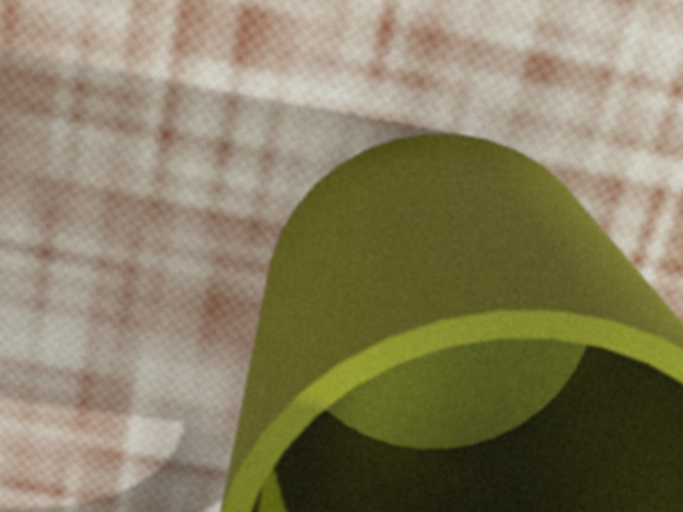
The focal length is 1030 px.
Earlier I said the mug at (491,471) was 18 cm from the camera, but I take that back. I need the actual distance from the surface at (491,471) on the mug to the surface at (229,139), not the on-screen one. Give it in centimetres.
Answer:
Roughly 7.9 cm.
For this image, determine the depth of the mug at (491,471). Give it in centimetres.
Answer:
The depth is 19.3 cm.
